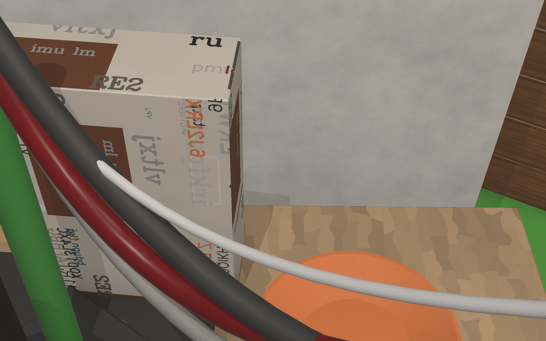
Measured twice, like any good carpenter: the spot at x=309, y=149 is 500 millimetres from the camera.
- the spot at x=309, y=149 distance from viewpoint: 500 millimetres
